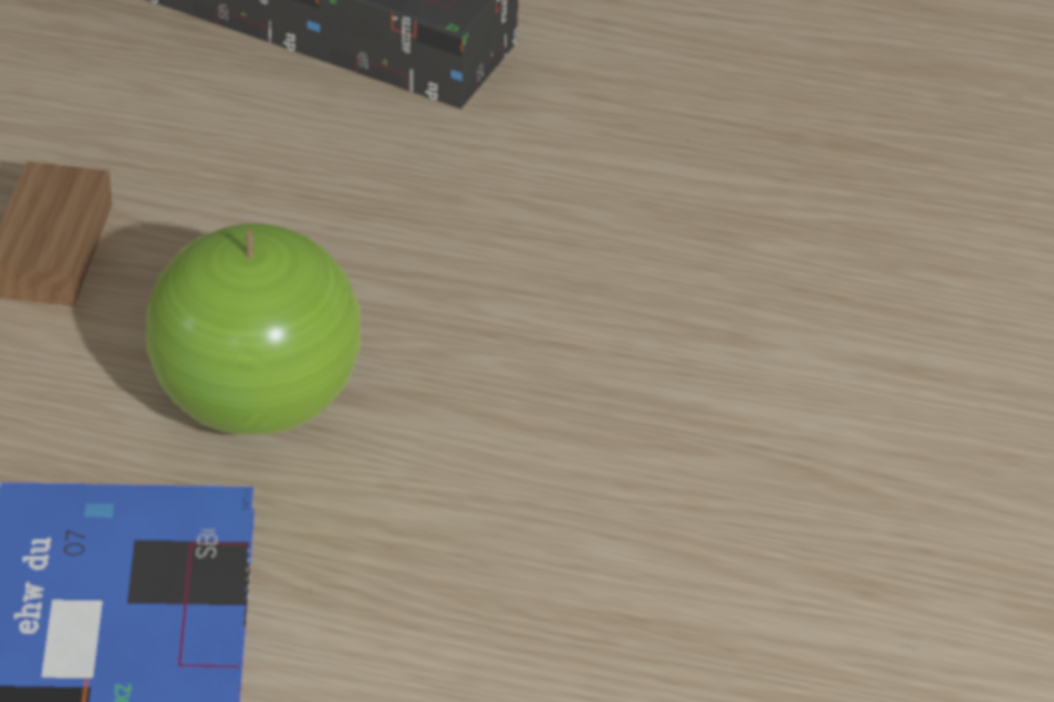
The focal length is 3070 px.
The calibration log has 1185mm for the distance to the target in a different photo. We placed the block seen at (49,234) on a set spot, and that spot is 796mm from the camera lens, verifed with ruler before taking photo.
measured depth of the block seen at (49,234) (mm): 796
